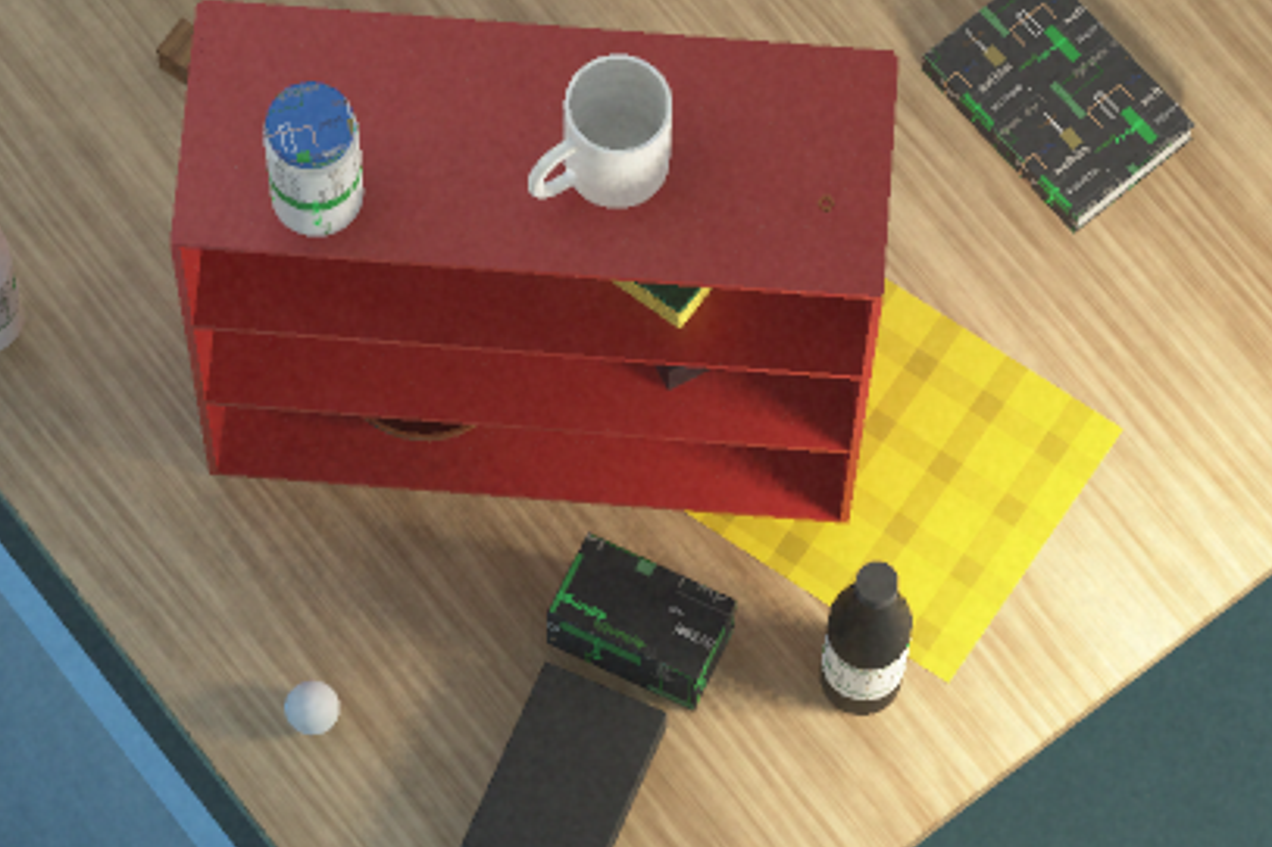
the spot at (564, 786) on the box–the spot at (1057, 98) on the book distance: 2.1 feet.
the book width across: 0.6 feet.
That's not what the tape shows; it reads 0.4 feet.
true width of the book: 0.4 feet.
